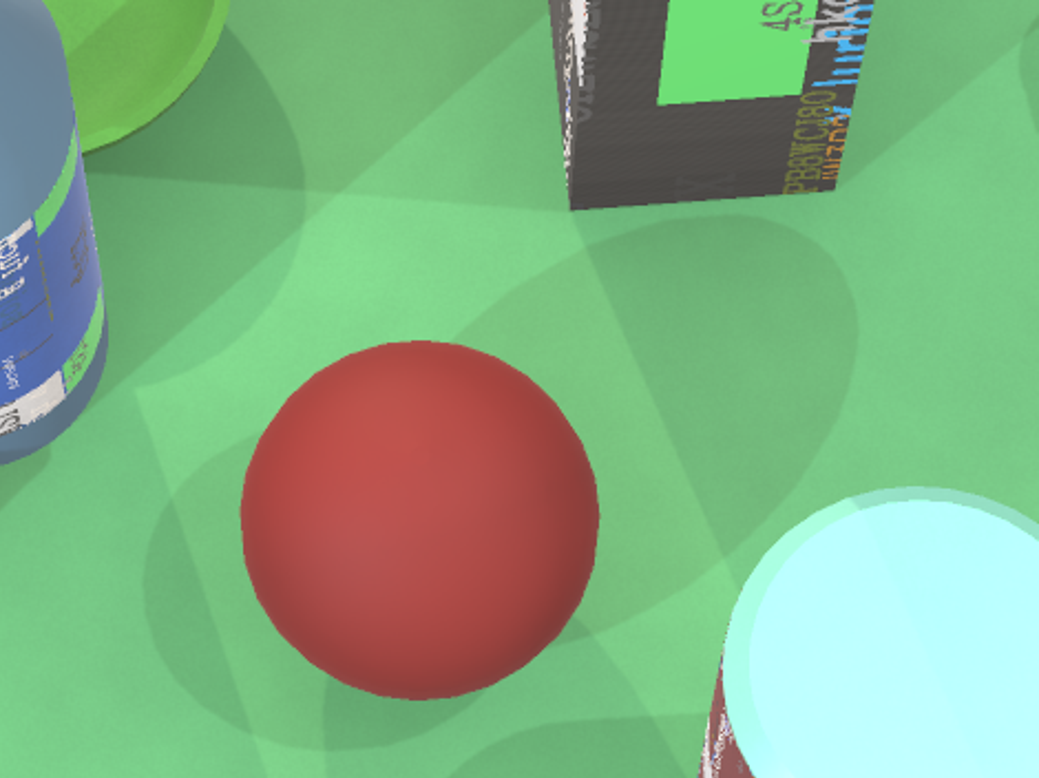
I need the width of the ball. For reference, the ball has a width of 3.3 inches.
3.3 inches
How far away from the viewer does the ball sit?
41.2 inches
